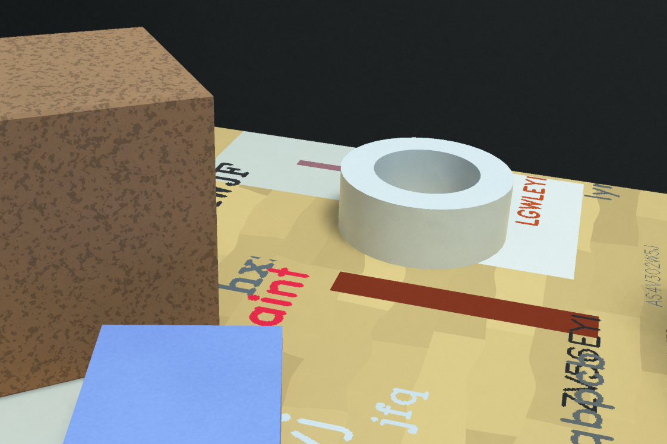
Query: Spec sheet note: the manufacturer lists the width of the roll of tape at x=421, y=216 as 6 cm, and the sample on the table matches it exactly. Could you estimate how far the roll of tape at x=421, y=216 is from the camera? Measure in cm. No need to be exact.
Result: 31
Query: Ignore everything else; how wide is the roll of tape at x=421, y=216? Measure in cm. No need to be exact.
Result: 6
